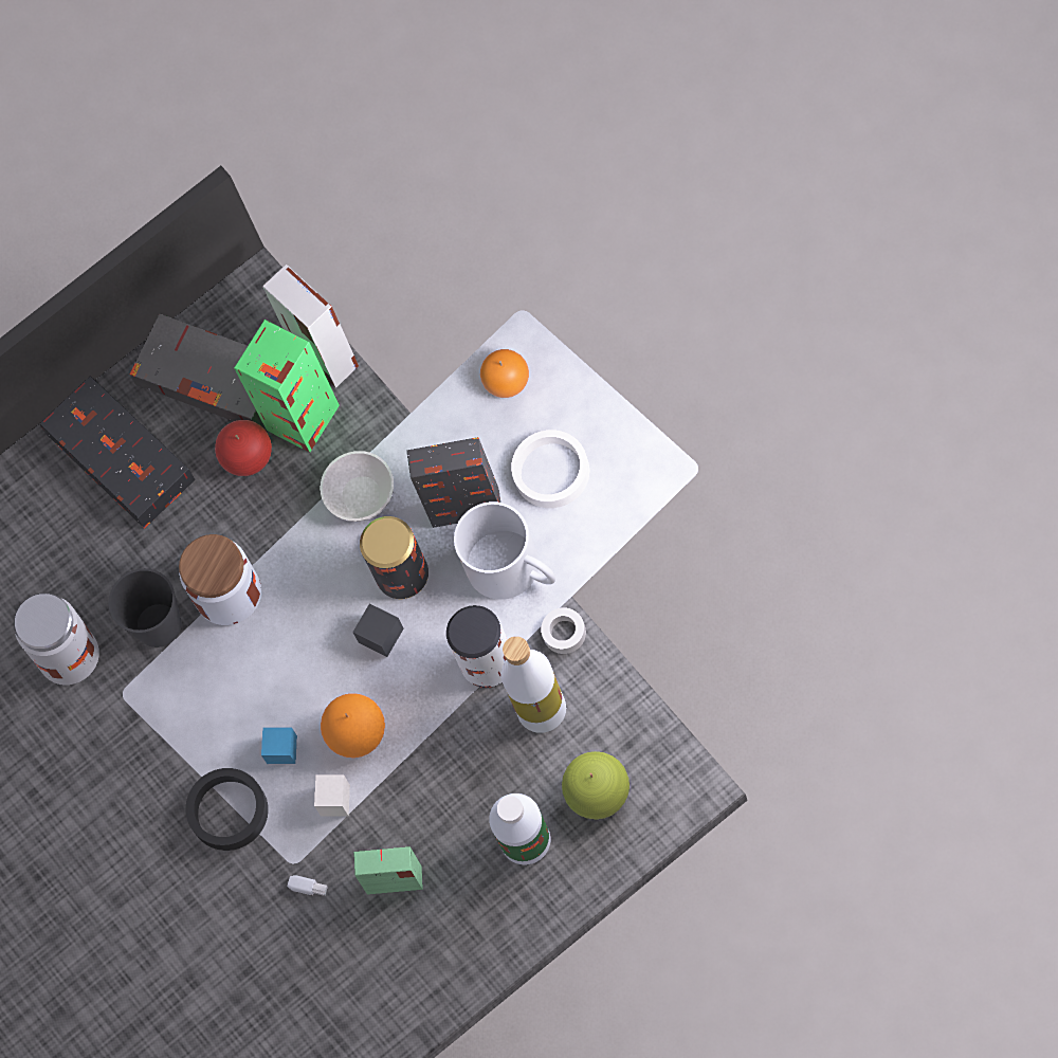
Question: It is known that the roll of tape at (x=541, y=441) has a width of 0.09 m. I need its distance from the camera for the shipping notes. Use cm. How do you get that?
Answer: True size = 9.0 cm (given)
Opposite edges: (514, 481), (586, 457)
Apparent size = √((586 - 514)² + (481 - 457)²) = 76 px
Focal length ≈ 4080 px
Distance = focal length × true size / apparent size = 4080 × 9.0 / 76 = 483.2 cm
